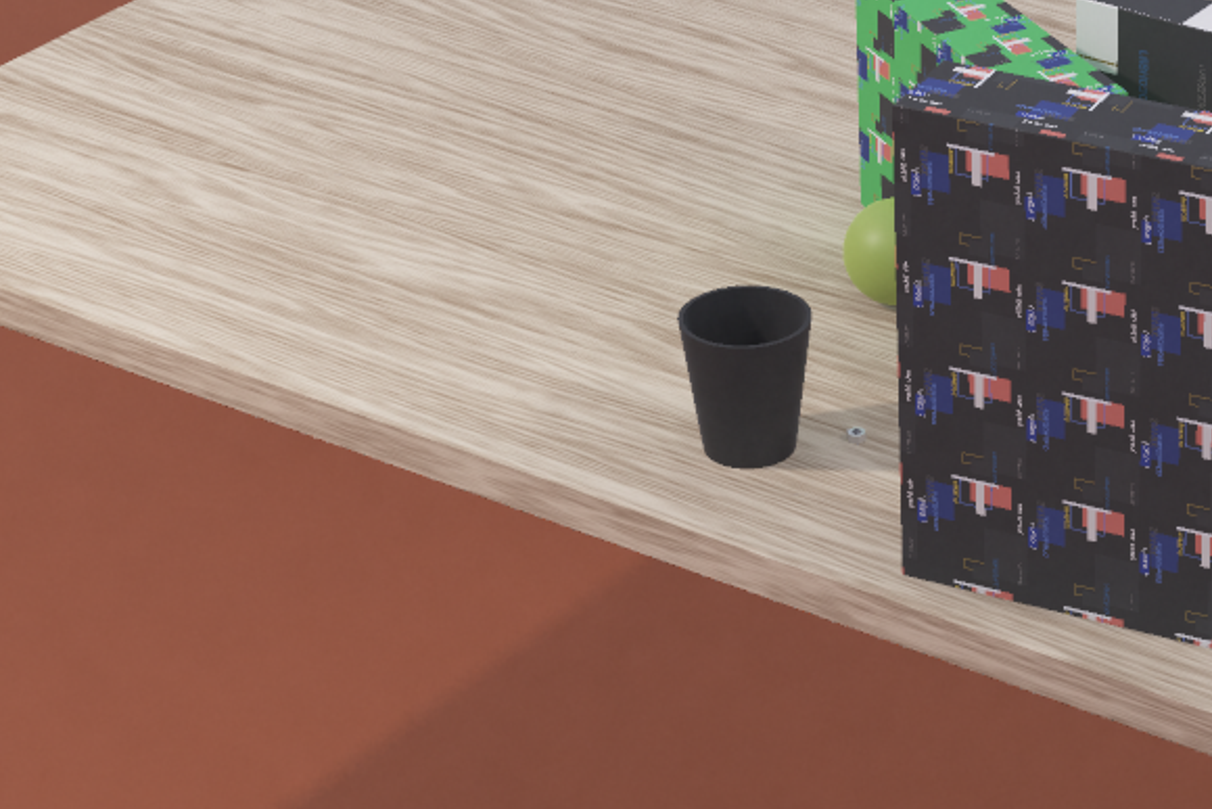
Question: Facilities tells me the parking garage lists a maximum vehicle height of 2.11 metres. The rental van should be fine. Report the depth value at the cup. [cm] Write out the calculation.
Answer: Physical size ≈ 6.2 cm
Edge pixels: (690, 376), (803, 376)
Apparent size = 803 - 690 = 113 px
Focal length ≈ 4840 px
Depth = focal length * physical size / apparent size = 4840 * 6.2 / 113 = 265.6 cm
